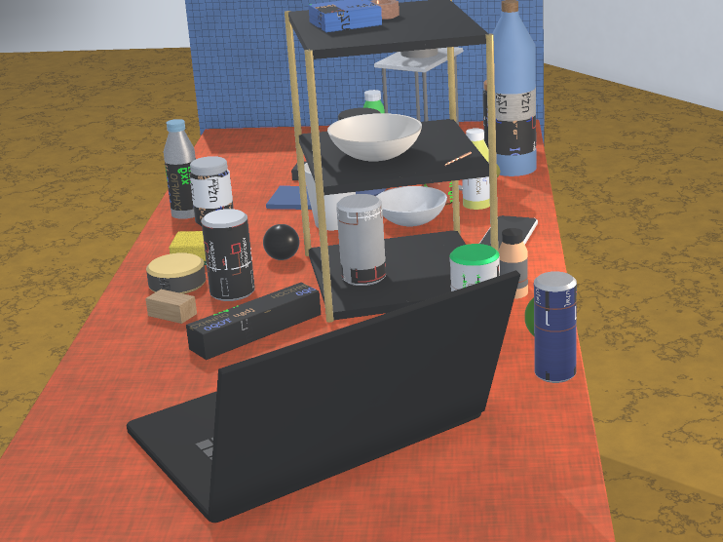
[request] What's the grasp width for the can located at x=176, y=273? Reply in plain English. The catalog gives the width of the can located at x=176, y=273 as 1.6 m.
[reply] It looks closer to 0.08 m, so I'd double-check that 1.6 m.
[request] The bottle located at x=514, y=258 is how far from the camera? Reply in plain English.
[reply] Close to 1.79 m.
